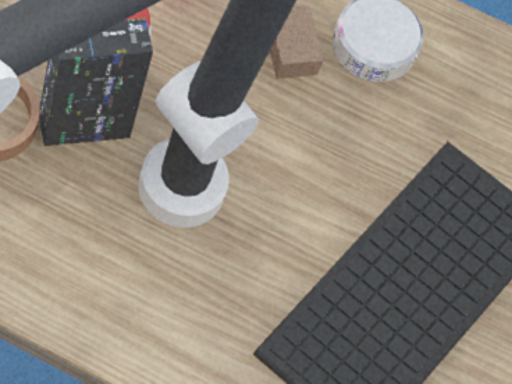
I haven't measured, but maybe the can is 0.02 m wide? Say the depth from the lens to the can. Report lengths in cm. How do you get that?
Real size: about 8.4 cm
Edge pixels: (338, 18), (415, 57)
Apparent size = sqrt((415 - 338)^2 + (57 - 18)^2) = 86 px
Focal length: about 1940 px
Depth = focal length * real size / apparent size = 1940 * 8.4 / 86 = 189.5 cm
